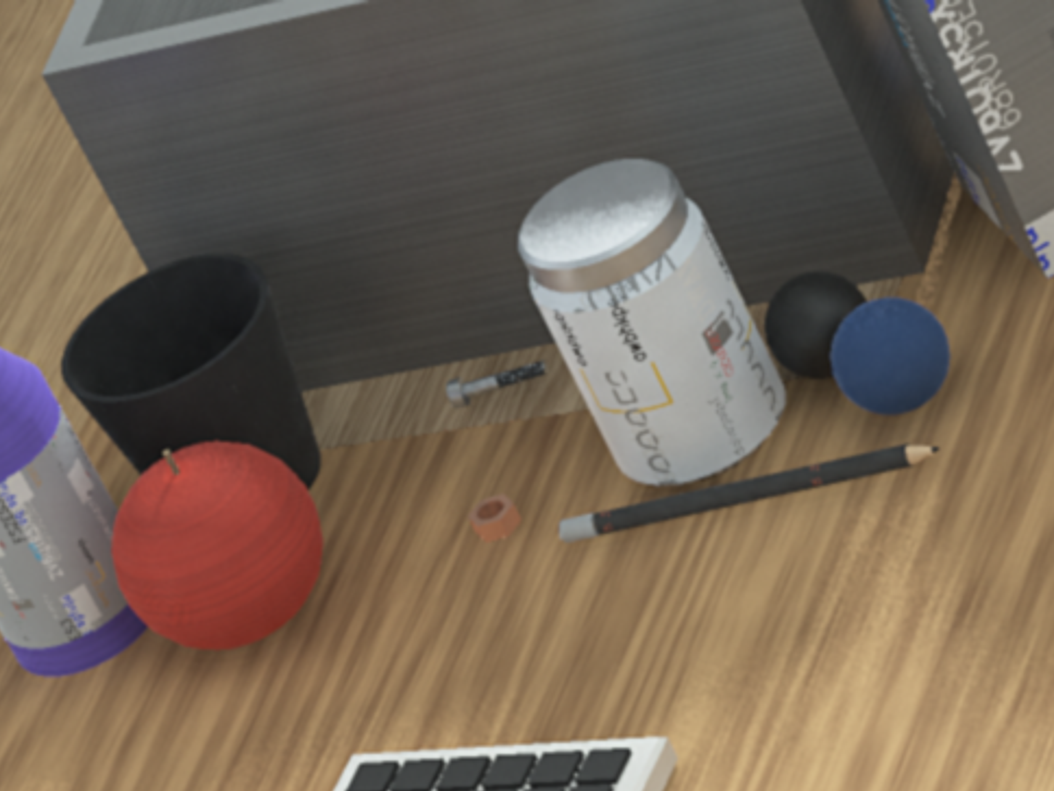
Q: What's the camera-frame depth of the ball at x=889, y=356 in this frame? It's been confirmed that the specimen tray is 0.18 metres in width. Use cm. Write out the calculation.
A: Physical size ≈ 4.1 cm
Edge pixels: (832, 356), (948, 356)
Size in the image = 948 − 832 = 116 px
Focal length ≈ 6430 px
Depth = focal length × physical size / size in the image = 6430 × 4.1 / 116 = 227.3 cm
